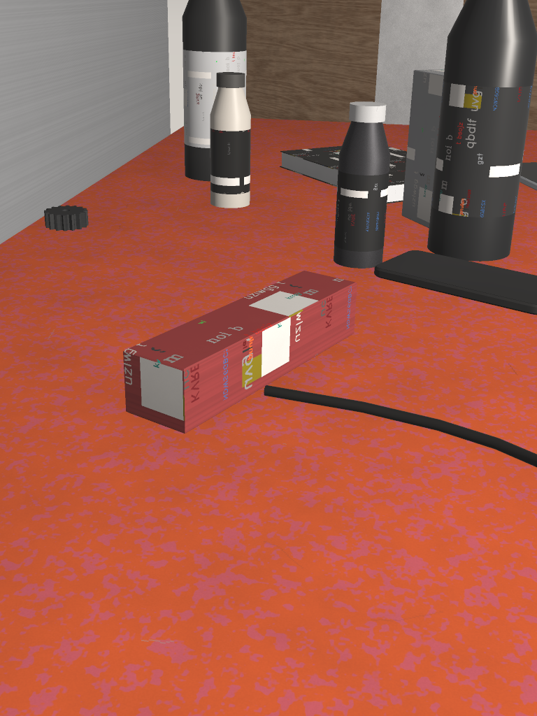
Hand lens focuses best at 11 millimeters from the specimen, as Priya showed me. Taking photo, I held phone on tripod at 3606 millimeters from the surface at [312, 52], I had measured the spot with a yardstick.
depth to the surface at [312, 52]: 3606 millimeters
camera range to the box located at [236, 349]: 354 millimeters
